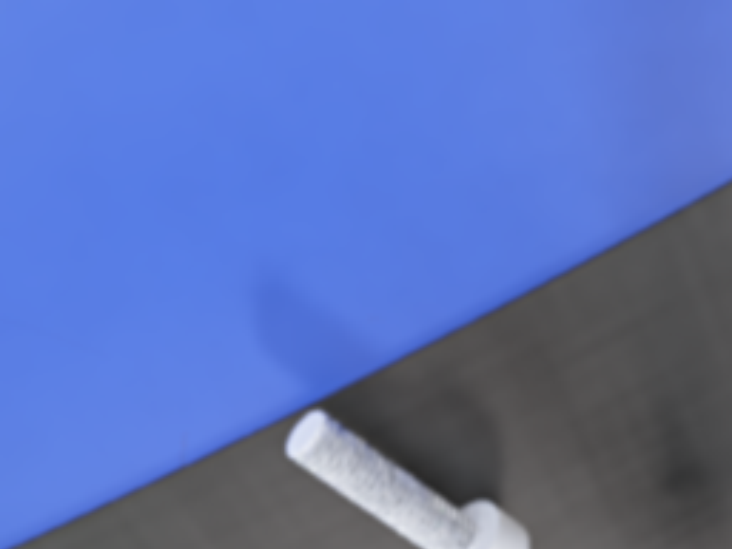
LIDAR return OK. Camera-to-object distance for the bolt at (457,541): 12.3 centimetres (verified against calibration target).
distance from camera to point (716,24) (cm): 11.3
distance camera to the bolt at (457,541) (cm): 12.3
